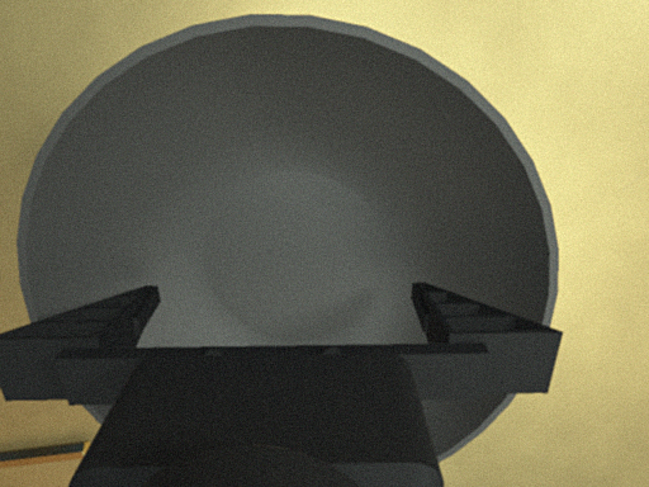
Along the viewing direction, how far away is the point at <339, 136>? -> 17 centimeters
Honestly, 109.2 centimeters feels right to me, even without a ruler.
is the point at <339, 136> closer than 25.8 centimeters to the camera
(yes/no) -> yes
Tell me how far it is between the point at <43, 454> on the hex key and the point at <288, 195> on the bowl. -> 19.2 centimeters
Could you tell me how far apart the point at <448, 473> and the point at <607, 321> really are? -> 11.5 centimeters
